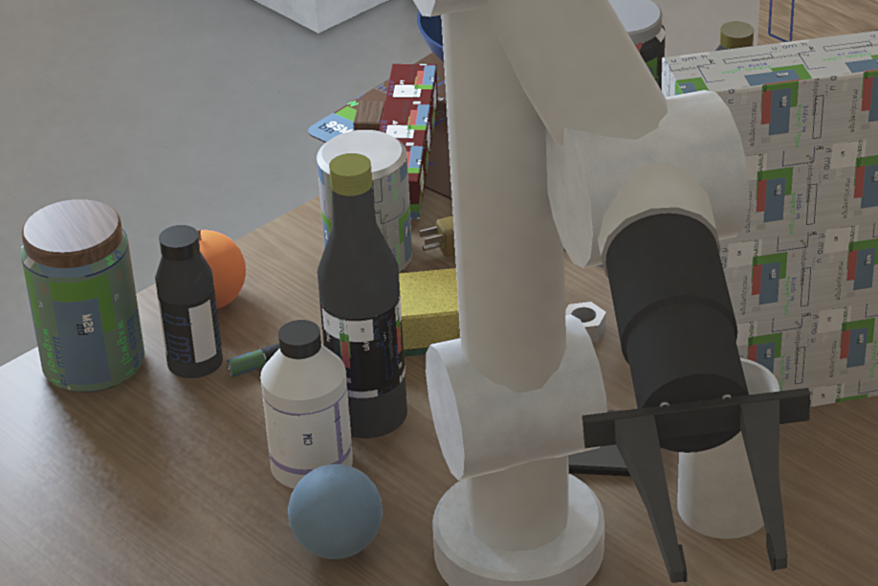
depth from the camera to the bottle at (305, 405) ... 1.53 meters
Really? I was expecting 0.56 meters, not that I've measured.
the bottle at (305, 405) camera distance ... 1.53 meters
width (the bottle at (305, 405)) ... 0.06 meters
